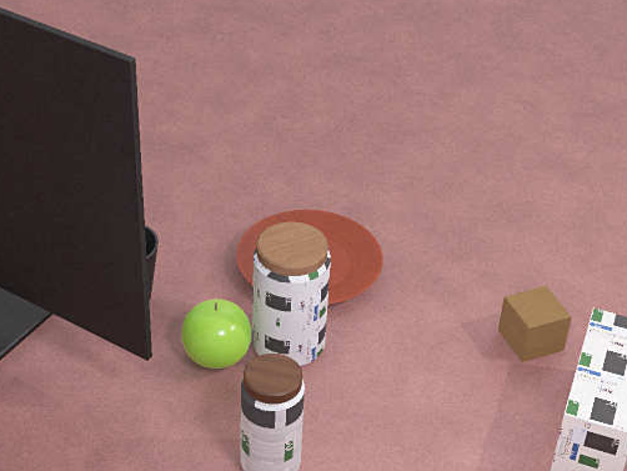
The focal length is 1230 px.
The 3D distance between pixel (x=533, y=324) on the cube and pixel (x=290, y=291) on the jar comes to 0.28 m.
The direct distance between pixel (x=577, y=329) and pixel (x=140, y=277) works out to 0.55 m.
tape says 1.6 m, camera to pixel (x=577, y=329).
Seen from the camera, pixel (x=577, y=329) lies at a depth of 1.6 m.
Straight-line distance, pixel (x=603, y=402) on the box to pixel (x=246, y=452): 0.39 m.
